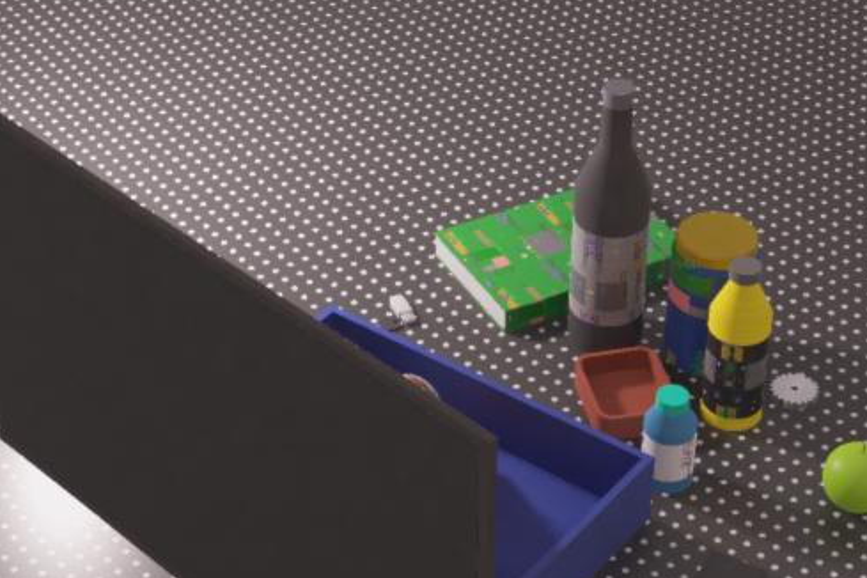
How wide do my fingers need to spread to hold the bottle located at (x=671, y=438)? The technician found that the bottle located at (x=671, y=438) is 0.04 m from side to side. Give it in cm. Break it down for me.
Real size ≈ 4.0 cm (your figure)
So the width is 4.0 cm.
